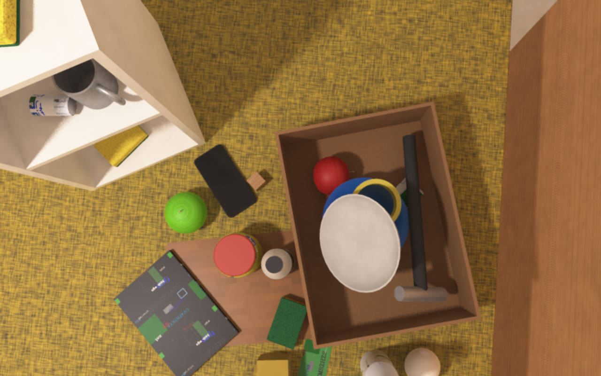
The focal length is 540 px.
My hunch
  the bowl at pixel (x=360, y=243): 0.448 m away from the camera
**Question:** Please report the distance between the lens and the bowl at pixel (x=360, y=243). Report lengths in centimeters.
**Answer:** 98.5 centimetres

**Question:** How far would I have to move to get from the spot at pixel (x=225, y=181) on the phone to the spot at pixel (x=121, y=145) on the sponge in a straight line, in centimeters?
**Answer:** 22.3 centimetres

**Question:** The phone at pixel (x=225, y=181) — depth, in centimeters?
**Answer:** 111 centimetres

